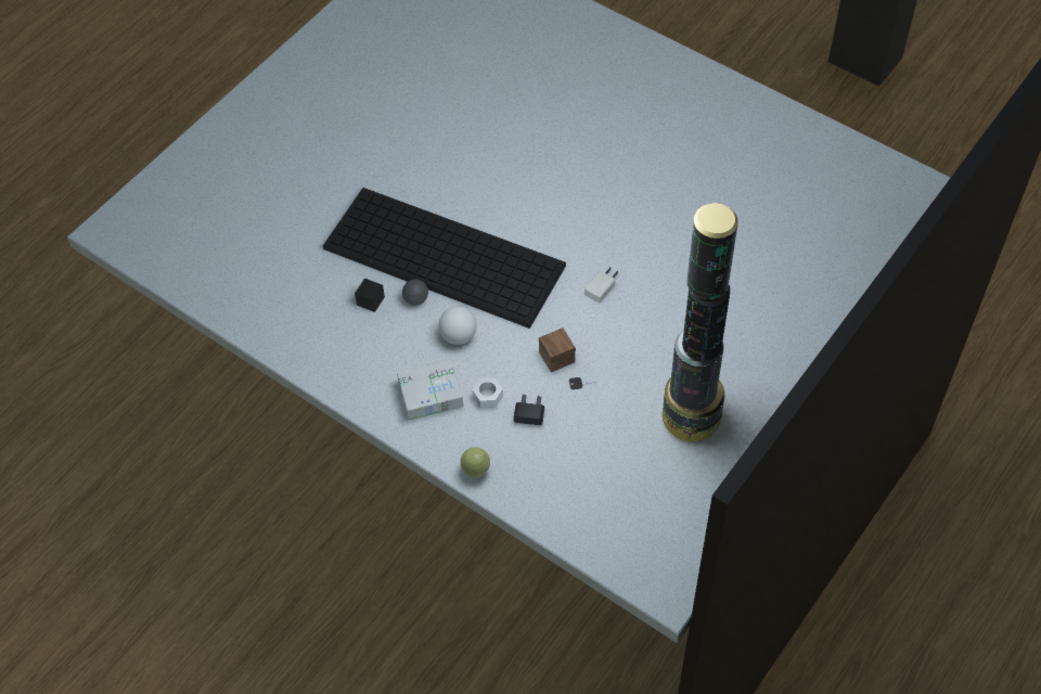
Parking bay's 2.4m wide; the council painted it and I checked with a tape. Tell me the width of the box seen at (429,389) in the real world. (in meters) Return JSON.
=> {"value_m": 0.08}
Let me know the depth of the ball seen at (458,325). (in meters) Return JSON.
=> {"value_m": 2.28}
